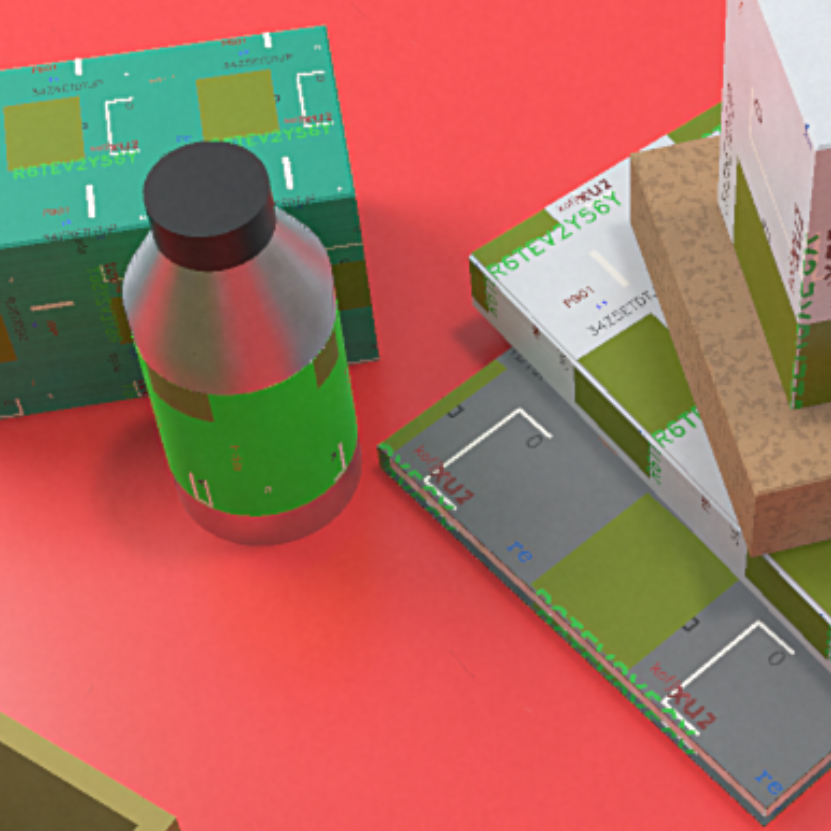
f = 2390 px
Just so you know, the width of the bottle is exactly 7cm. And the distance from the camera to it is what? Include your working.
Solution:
Real size ≈ 7.0 cm (your figure)
Edges: (143, 368), (339, 316)
Size in pixels = √((339 - 143)² + (368 - 316)²) = 203 px
Distance from the camera = focal length × real size / size in pixels = 2390 × 7.0 / 203 = 82.4 cm
